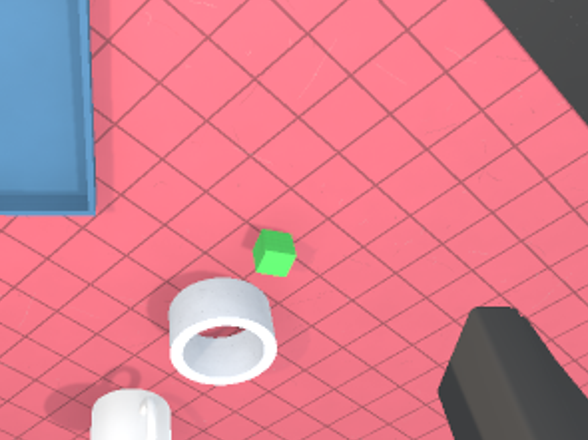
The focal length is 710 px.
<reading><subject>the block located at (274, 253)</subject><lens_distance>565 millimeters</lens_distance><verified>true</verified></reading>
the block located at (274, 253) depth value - 565 millimeters
